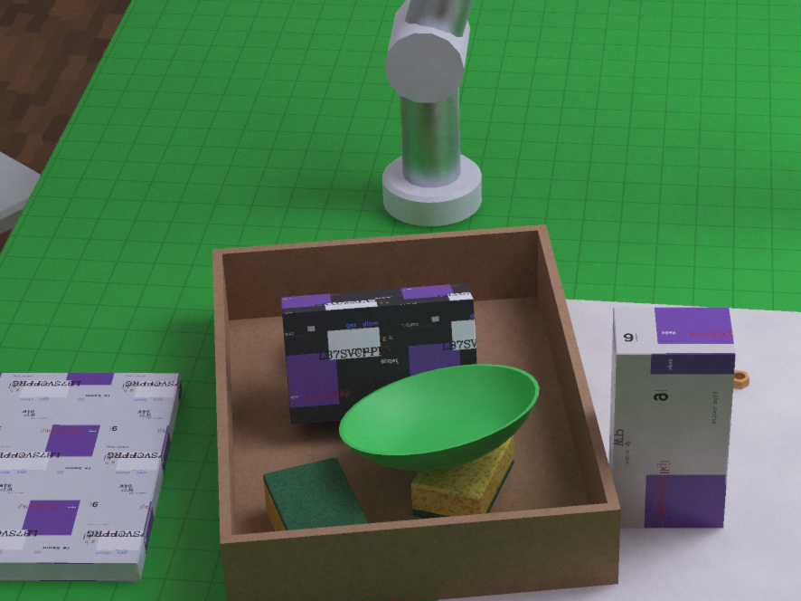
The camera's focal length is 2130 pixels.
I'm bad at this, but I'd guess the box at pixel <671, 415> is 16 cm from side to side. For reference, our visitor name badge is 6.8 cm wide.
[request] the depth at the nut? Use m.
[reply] 1.84
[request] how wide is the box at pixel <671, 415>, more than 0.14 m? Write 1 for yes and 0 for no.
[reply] 0
